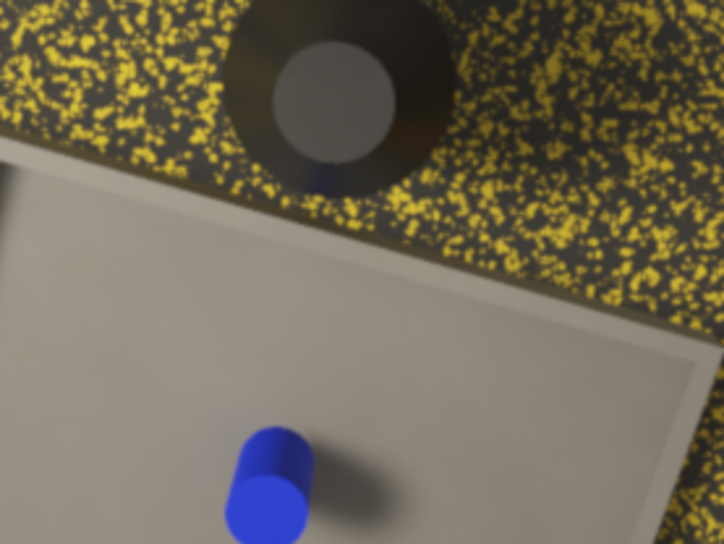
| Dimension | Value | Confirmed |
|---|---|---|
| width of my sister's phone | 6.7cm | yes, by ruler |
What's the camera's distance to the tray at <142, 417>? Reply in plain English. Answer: The range from the camera to the tray at <142, 417> is 48.9cm.
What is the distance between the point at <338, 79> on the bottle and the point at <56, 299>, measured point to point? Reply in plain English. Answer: As the crow flies, the point at <338, 79> on the bottle to the point at <56, 299> is 19.1cm.
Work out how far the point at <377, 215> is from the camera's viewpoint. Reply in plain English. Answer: Measured from the camera, the point at <377, 215> is 47.2cm away.
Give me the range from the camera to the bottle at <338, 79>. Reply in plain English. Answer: Relative to the camera, the bottle at <338, 79> sits at a depth of 32.7cm.
